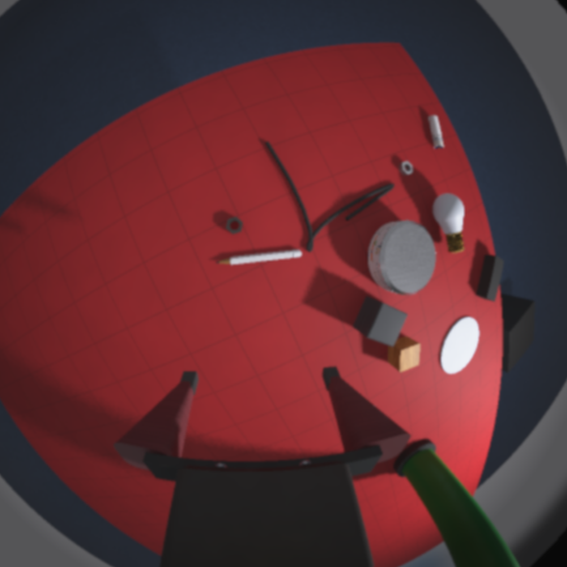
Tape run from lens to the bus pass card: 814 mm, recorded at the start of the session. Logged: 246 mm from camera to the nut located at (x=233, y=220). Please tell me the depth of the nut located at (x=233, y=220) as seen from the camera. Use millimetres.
246
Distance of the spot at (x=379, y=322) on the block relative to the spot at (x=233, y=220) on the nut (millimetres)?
187
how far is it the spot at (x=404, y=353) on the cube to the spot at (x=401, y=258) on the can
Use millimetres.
117
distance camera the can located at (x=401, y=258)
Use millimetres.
255
